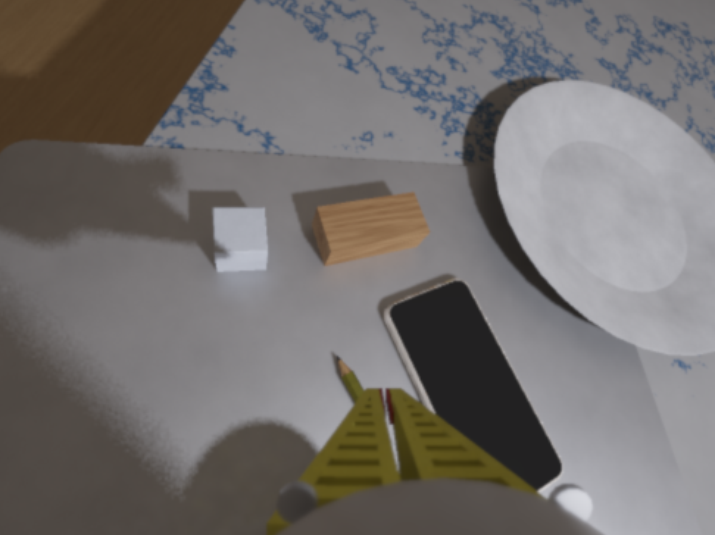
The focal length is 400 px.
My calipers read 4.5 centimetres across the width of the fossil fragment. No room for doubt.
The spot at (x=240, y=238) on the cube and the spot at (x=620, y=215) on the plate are 33.6 centimetres apart.
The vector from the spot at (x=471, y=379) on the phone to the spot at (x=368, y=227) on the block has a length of 12.3 centimetres.
